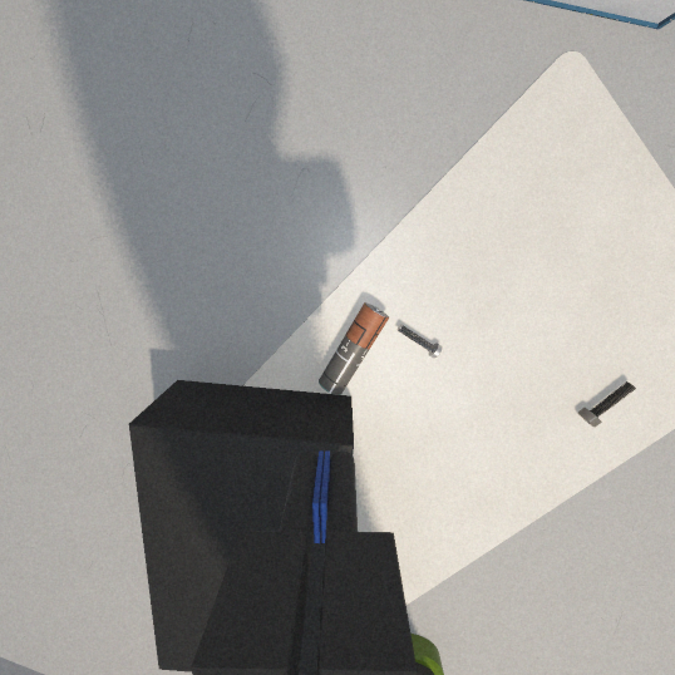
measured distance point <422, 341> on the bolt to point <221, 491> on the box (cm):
17.4
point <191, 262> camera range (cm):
23.7
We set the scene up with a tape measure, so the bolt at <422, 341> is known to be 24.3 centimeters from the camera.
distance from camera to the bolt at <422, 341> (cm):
24.3
